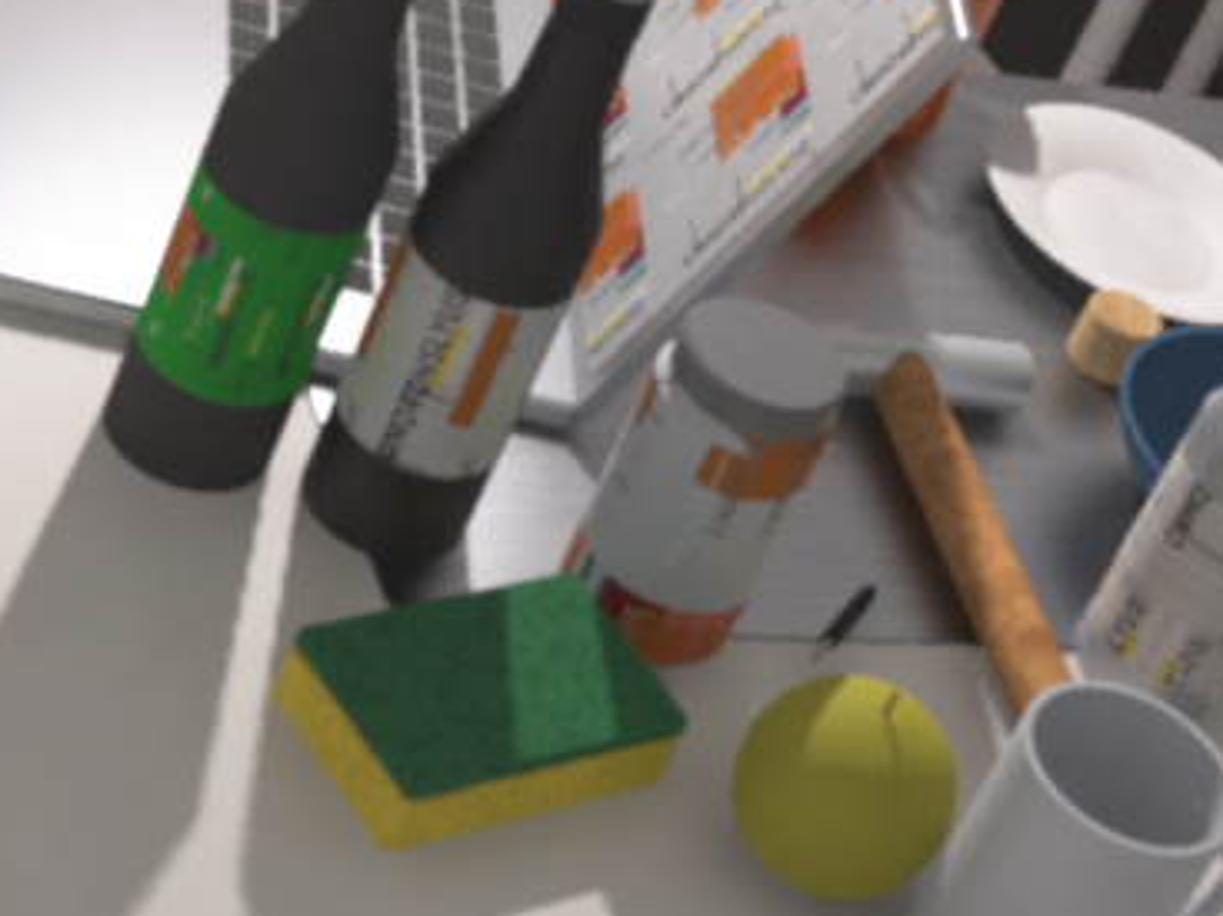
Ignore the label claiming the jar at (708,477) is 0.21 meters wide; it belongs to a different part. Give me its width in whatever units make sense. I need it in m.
0.06 meters
